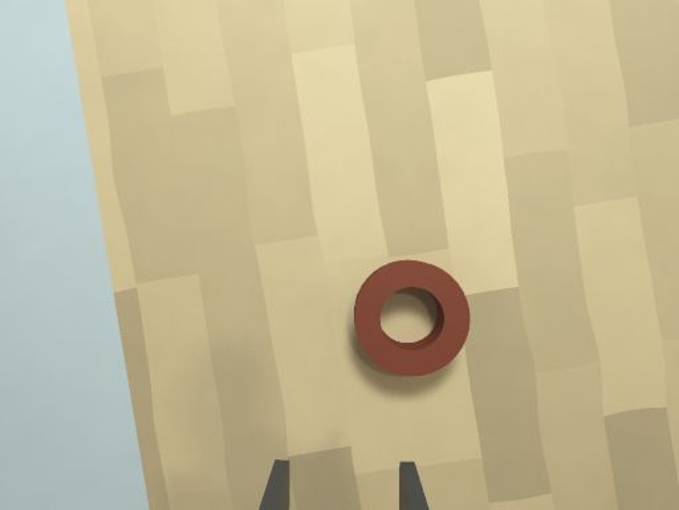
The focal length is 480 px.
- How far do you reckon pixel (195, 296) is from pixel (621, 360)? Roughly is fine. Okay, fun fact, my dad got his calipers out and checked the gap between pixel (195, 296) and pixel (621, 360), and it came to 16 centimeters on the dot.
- 16 centimeters
